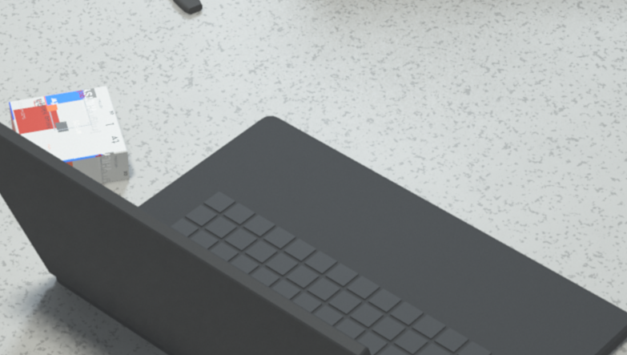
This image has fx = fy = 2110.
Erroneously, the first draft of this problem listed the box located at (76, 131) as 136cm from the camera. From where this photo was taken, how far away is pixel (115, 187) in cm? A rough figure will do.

Approximately 153cm

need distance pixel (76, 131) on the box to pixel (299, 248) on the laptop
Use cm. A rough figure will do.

Approximately 20cm

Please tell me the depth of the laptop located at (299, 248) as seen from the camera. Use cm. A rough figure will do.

Approximately 146cm

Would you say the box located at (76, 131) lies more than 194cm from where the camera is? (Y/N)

N

